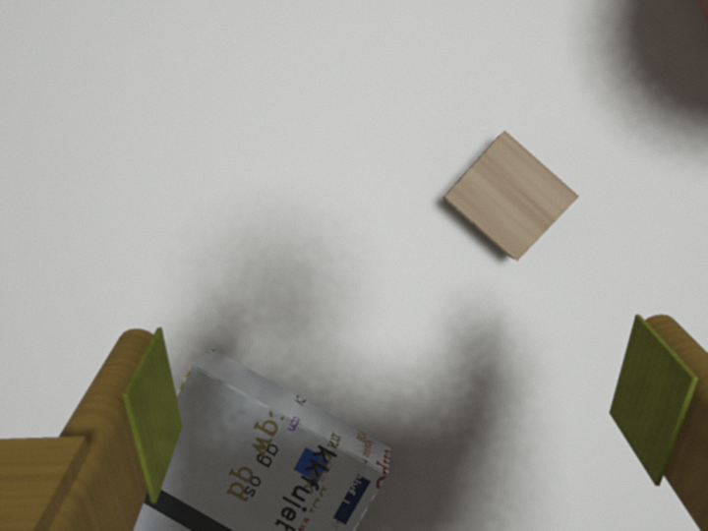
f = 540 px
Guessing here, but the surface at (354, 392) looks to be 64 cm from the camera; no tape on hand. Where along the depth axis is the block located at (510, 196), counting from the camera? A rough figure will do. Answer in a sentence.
The block located at (510, 196) sits about 18 cm away.
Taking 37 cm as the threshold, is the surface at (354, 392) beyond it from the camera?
no
